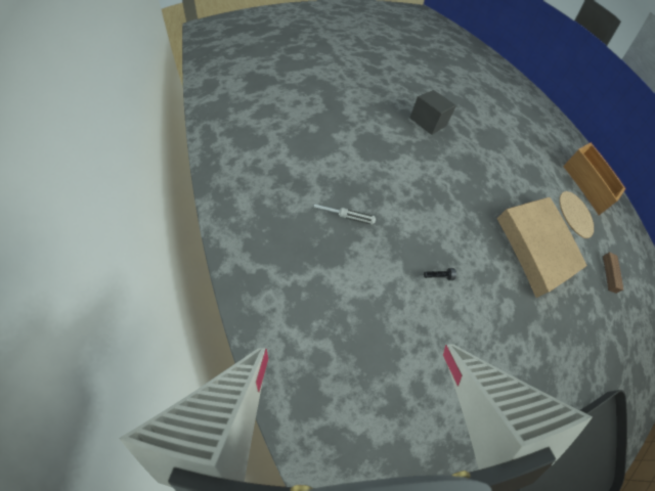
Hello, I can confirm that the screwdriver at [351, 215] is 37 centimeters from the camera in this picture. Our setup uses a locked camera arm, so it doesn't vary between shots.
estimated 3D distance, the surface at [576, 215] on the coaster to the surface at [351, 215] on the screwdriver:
48 centimeters
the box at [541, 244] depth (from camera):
35 centimeters
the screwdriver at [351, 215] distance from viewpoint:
37 centimeters
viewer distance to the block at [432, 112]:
44 centimeters
